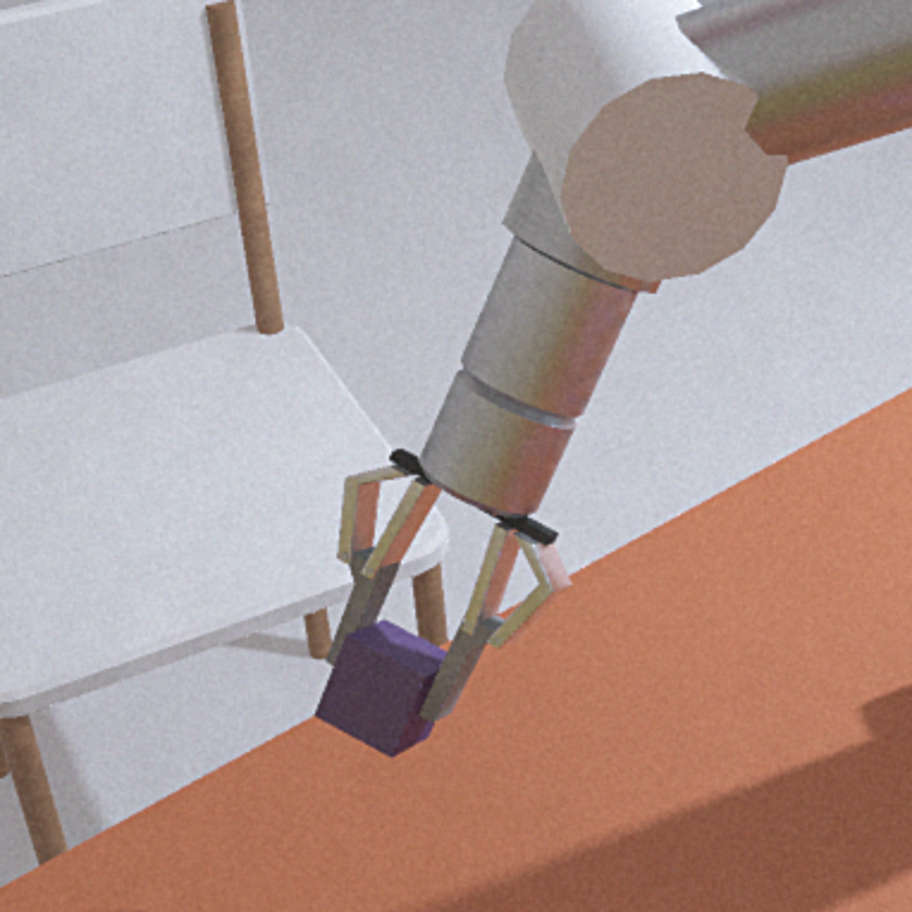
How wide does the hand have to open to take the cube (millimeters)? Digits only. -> 48
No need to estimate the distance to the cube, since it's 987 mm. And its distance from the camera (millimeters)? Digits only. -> 987
